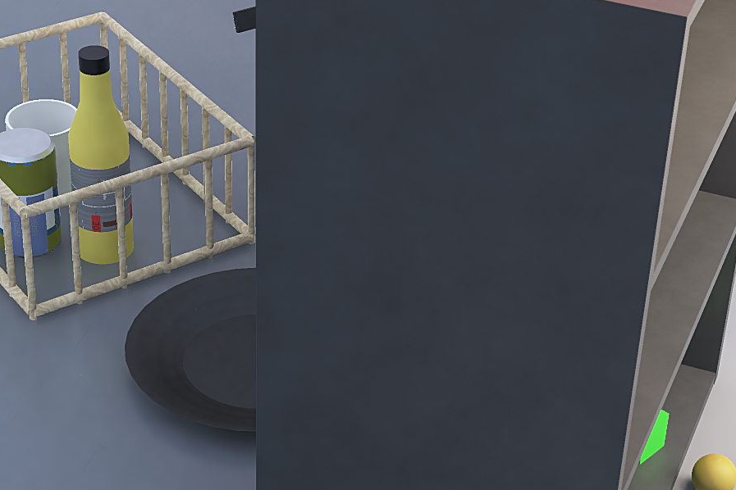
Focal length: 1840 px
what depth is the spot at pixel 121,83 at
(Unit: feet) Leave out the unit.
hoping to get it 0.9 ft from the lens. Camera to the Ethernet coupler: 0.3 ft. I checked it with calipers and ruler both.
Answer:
6.9
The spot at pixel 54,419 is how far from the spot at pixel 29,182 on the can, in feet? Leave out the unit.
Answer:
0.9
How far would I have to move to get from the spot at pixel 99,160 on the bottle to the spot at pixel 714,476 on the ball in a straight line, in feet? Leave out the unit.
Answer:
2.2
